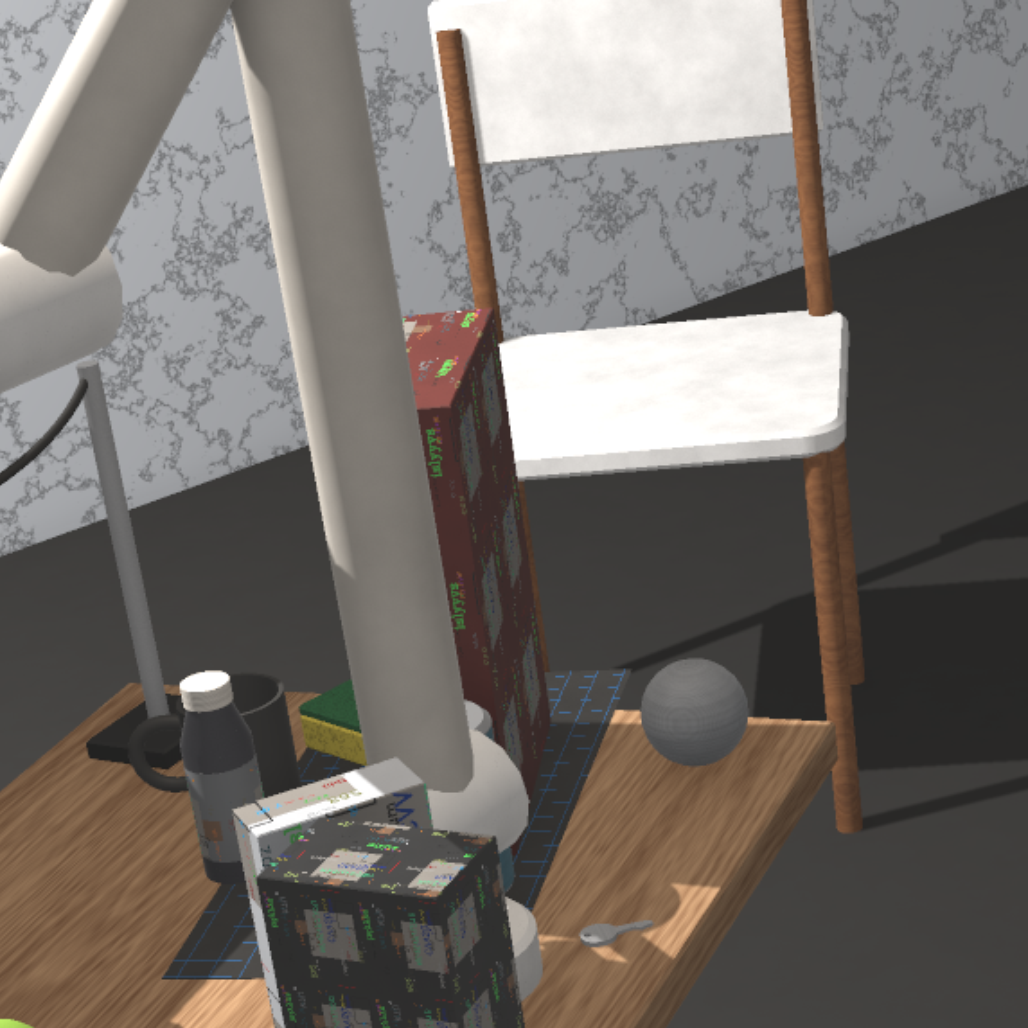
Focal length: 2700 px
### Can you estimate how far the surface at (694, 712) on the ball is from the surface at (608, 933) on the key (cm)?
20cm

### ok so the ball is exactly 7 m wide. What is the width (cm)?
Roughly 7cm. The 7 m figure must have the wrong number or unit.

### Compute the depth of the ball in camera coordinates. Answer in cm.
166cm

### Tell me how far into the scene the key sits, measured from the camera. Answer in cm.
152cm

